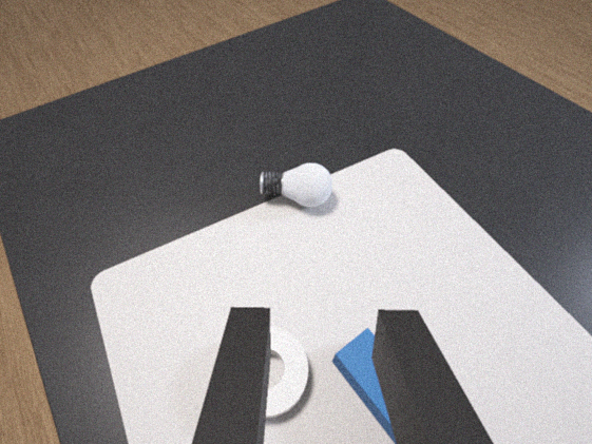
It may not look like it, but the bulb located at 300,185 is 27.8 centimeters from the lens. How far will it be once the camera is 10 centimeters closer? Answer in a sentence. It works out to 17.8 centimeters.
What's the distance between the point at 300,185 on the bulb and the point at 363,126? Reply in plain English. Straight-line distance, the point at 300,185 on the bulb to the point at 363,126: 13.3 centimeters.
